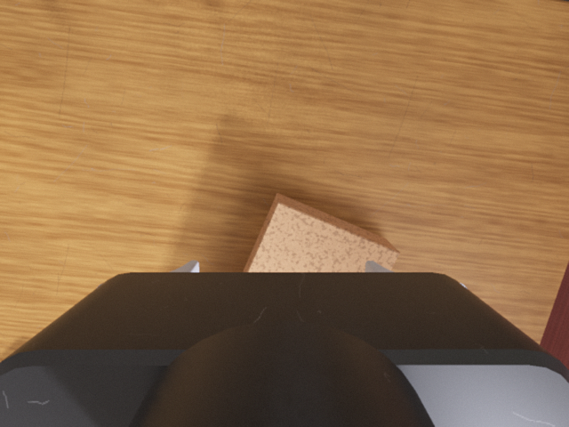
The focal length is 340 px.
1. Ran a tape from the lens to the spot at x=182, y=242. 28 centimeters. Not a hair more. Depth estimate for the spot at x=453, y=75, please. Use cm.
25.4 cm
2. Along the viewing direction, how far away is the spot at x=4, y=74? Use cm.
24.4 cm
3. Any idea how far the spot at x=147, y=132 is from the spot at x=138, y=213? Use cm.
6.5 cm
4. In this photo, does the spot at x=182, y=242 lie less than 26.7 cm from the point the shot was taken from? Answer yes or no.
no
